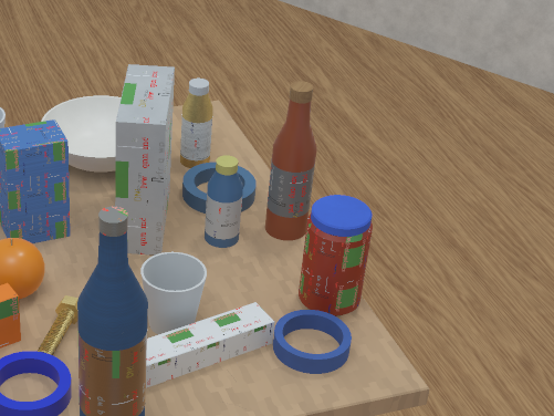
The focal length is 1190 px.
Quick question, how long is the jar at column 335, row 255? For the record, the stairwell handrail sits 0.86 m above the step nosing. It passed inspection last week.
0.15 m
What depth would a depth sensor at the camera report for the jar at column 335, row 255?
1.49 m
